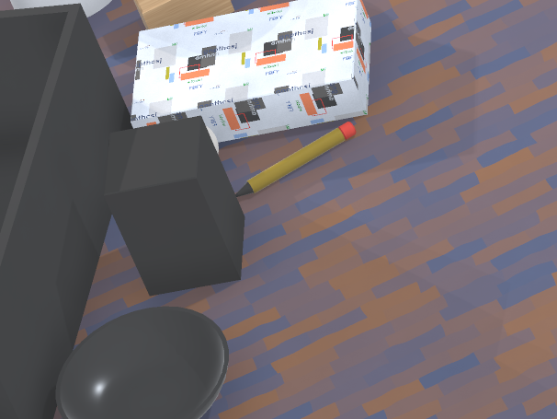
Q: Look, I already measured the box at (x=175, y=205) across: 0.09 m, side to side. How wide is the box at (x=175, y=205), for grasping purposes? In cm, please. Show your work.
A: Real size = 9.0 cm (from the question)
No estimate is needed, so the answer is 9.0 cm.
